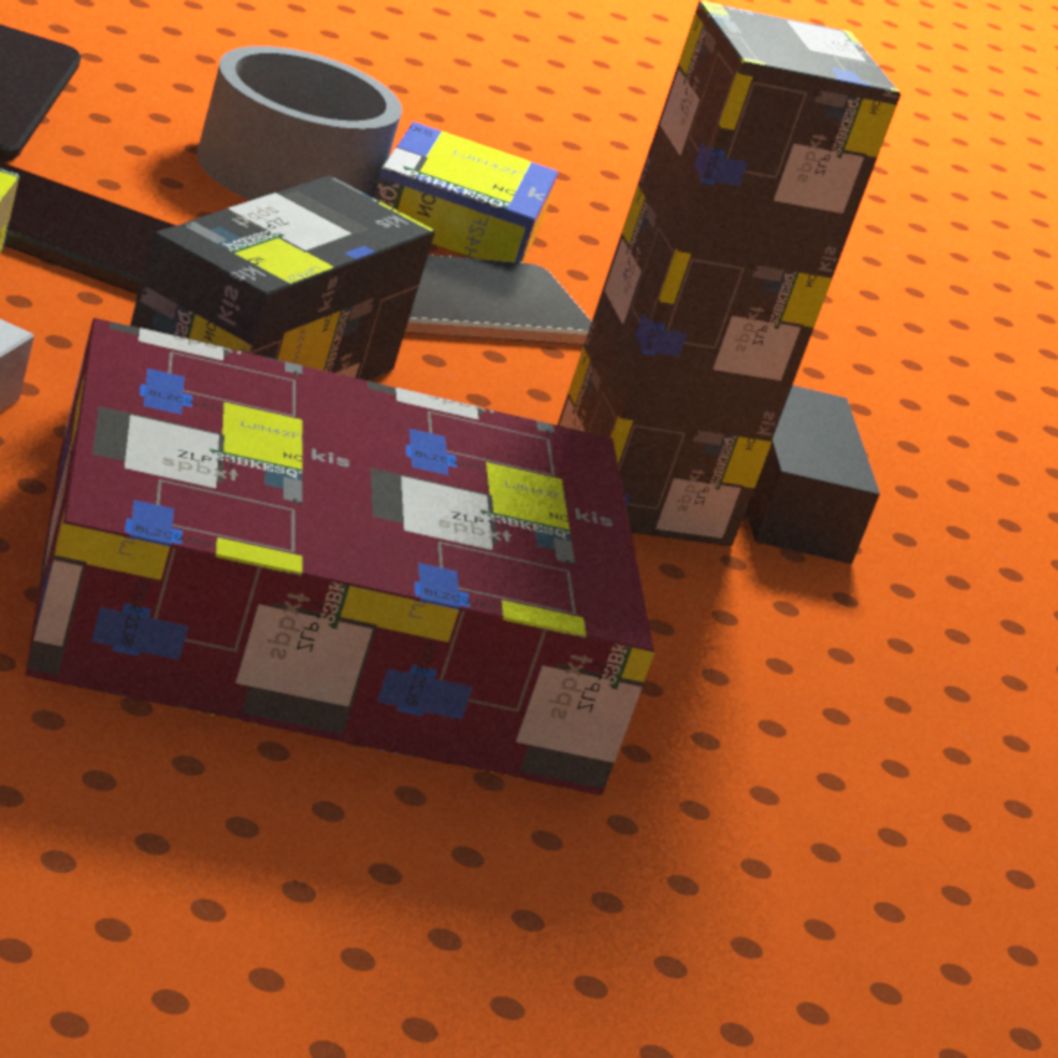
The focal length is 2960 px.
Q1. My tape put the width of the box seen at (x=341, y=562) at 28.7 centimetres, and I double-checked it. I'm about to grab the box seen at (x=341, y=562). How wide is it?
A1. 28.7 centimetres

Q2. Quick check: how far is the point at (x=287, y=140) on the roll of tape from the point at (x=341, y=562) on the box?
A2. 59.8 centimetres

